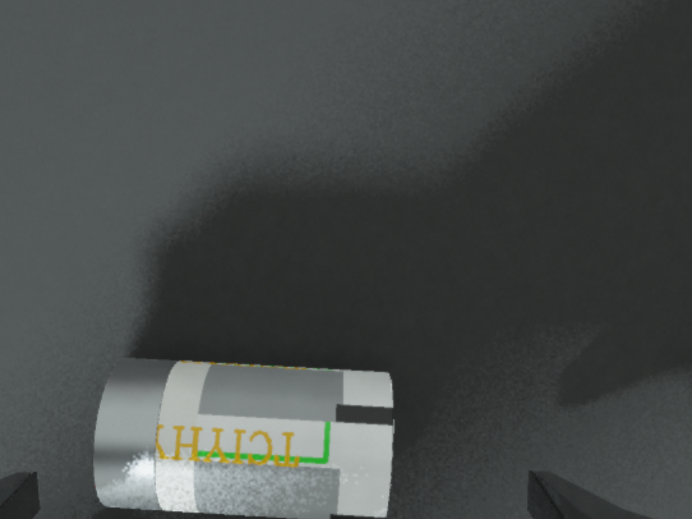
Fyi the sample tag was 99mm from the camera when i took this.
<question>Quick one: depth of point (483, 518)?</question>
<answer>It's 169mm away.</answer>
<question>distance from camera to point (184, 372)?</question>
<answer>140mm or so.</answer>
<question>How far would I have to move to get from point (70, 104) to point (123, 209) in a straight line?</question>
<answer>Estimated: 26mm.</answer>
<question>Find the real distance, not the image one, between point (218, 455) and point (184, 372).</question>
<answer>Somewhere around 20mm.</answer>
